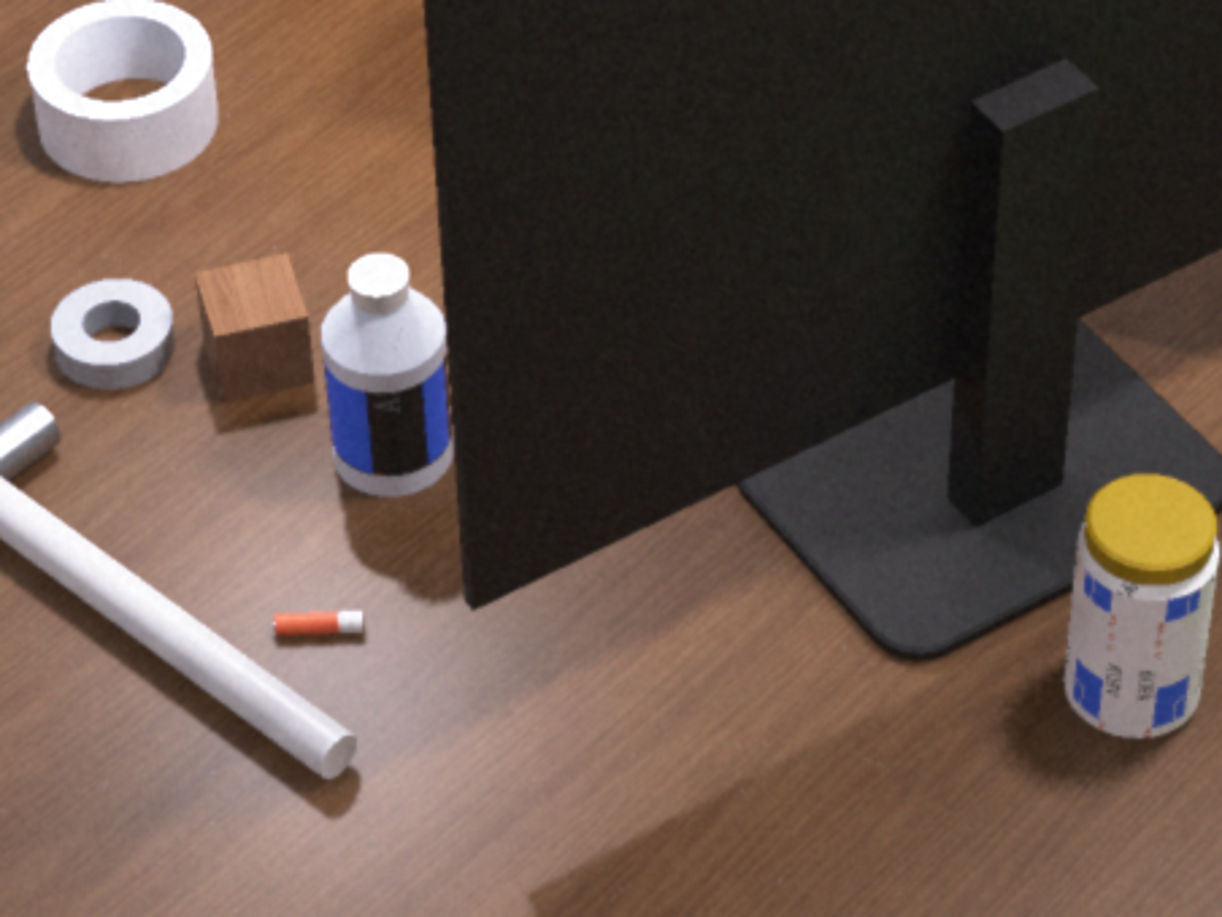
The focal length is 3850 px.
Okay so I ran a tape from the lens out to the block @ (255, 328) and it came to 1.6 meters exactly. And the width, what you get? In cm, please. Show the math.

Depth = 160.0 cm (as stated)
Endpoints: (203, 339), (306, 316)
Size in the image = √((306 − 203)² + (339 − 316)²) = 106 px
Physical size = depth × size in the image ÷ focal length = 160.0 × 106 ÷ 3850 = 4.4 cm
